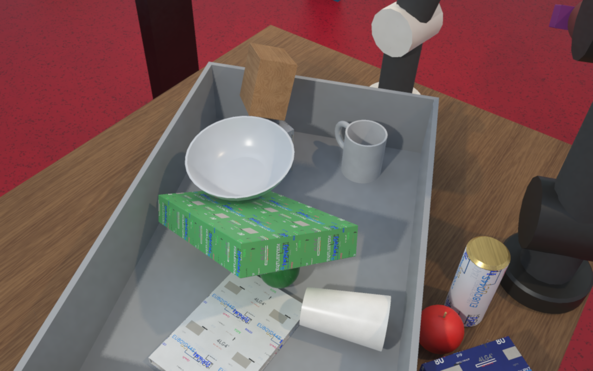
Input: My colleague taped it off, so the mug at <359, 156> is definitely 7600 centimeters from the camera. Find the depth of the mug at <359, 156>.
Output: 7600 centimeters can't be right. It looks like about 90.4 centimeters.
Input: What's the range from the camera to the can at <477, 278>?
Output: approx. 68.2 centimeters
